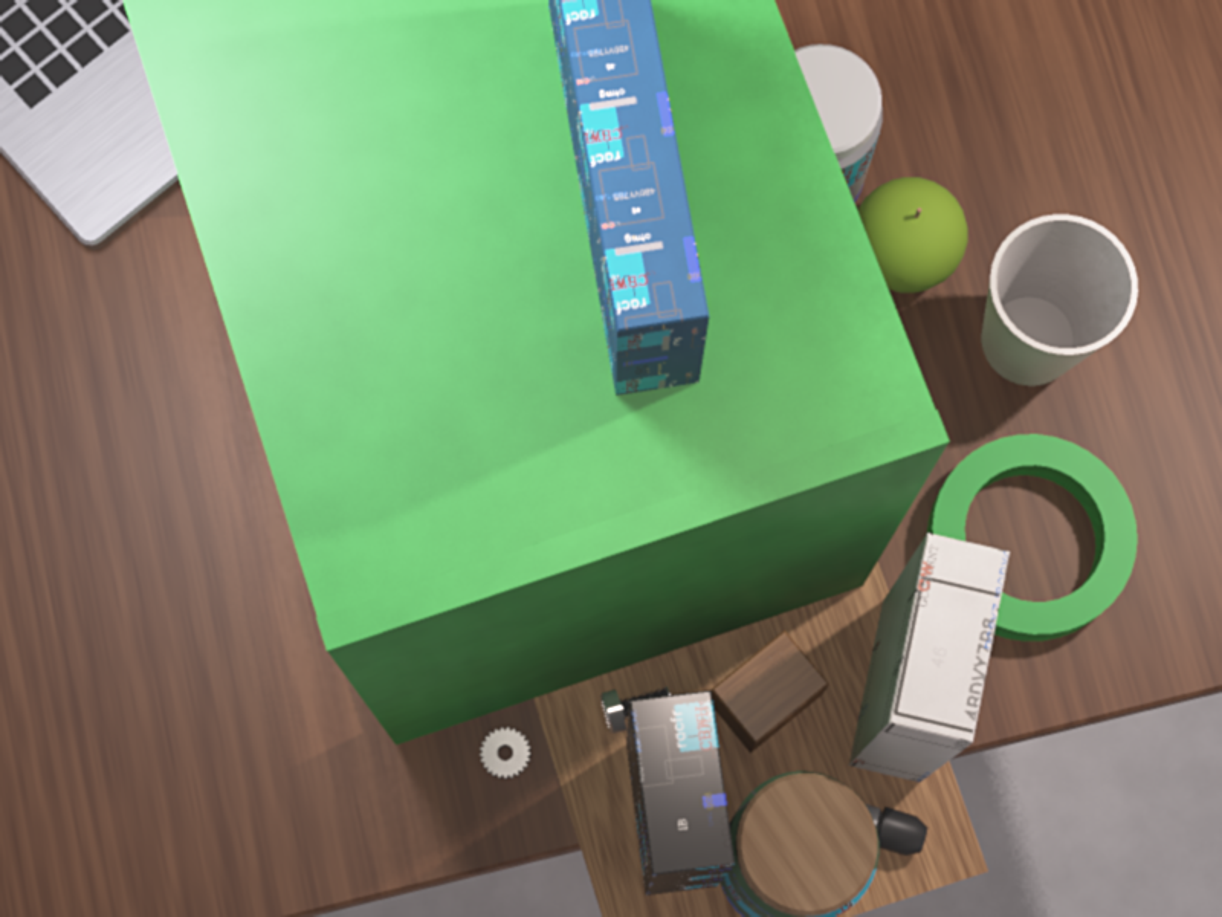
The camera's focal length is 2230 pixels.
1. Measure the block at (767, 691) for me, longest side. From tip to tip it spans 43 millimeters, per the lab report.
43 millimeters.
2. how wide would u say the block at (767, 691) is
30 millimeters.
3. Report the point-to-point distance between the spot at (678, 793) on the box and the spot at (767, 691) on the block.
120 millimeters.
